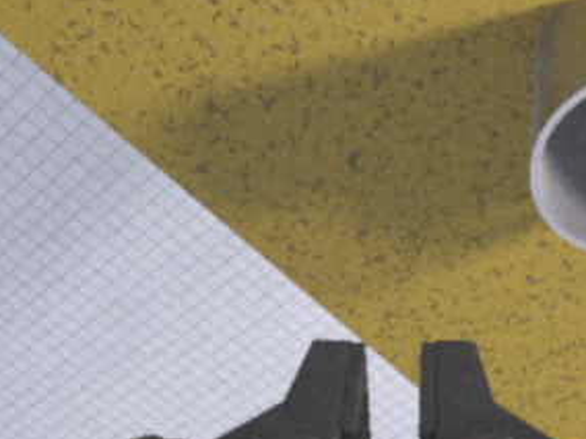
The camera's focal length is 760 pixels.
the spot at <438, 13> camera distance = 0.344 m.
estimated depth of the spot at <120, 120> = 0.411 m.
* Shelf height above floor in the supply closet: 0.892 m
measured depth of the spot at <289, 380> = 1.849 m.
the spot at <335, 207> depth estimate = 0.418 m.
